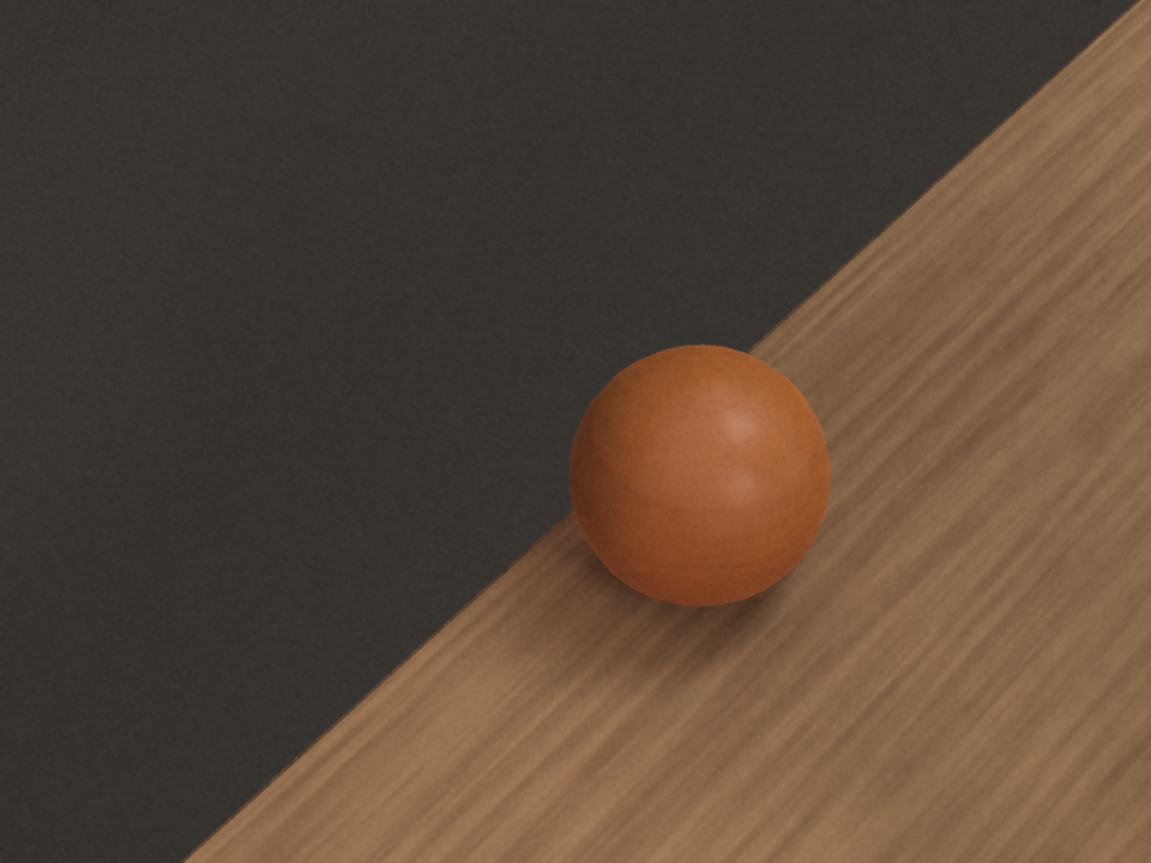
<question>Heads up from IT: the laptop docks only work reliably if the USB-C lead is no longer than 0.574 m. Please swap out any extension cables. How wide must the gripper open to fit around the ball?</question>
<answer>0.065 m.</answer>
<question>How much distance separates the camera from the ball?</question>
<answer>0.678 m.</answer>
